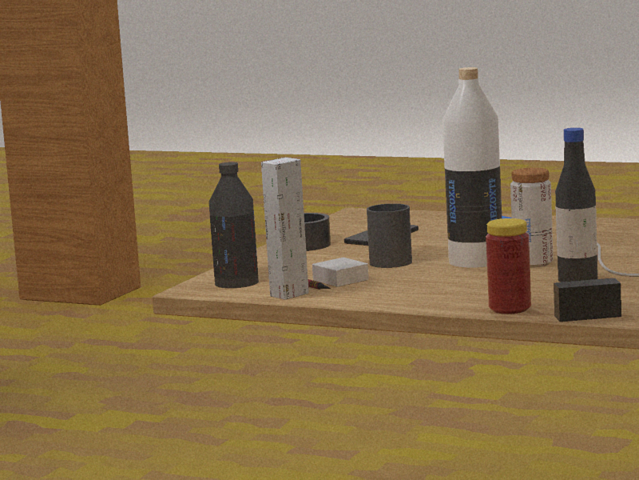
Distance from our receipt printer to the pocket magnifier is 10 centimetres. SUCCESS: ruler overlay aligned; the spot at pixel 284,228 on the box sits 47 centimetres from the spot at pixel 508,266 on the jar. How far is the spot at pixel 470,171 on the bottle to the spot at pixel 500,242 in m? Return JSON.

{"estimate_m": 0.4}

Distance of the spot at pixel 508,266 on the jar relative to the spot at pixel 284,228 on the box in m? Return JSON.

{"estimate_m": 0.47}

